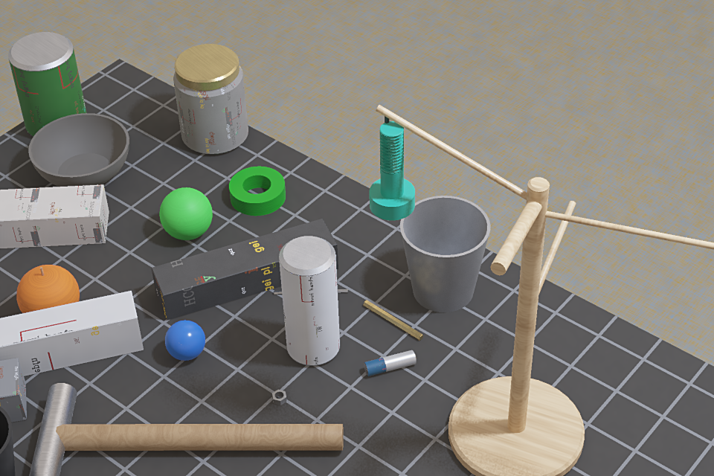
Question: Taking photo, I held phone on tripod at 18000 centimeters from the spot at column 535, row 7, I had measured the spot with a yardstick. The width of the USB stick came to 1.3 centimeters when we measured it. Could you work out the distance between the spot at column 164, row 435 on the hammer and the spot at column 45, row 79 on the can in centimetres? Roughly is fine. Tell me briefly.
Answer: Around 49 centimeters, point to point.

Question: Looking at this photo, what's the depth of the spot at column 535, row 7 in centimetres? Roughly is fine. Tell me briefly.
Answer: It looks closer to 333 centimeters, so I'd double-check that 18000 centimeters.

